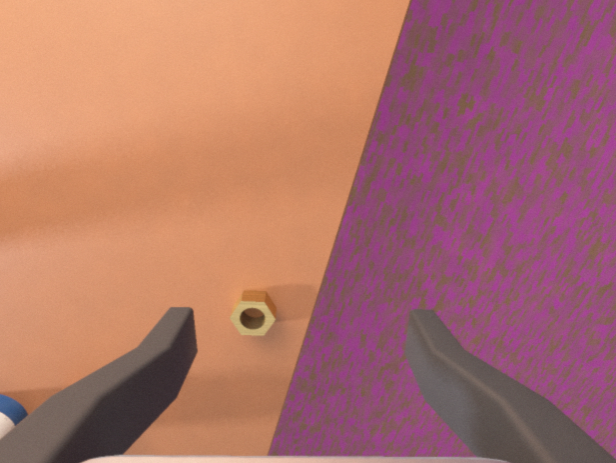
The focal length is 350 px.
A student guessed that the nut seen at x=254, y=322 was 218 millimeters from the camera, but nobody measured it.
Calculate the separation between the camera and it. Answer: Approx. 290 millimeters.
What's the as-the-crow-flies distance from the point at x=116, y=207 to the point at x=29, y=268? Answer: Approx. 94 millimeters.
